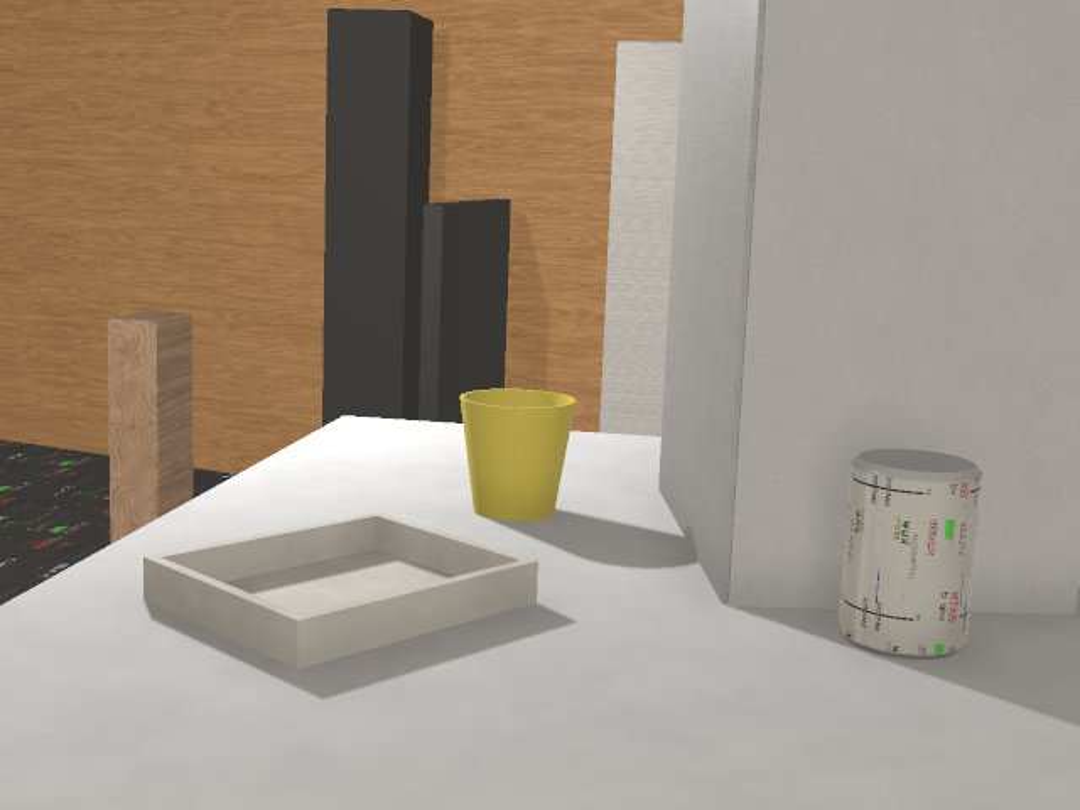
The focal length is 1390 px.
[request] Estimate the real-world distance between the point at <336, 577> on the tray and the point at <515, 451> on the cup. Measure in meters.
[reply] Approximately 0.208 metres.
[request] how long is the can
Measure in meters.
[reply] Approximately 0.12 metres.
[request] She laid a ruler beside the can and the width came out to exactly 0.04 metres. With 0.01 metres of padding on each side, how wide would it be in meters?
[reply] 0.06 metres.
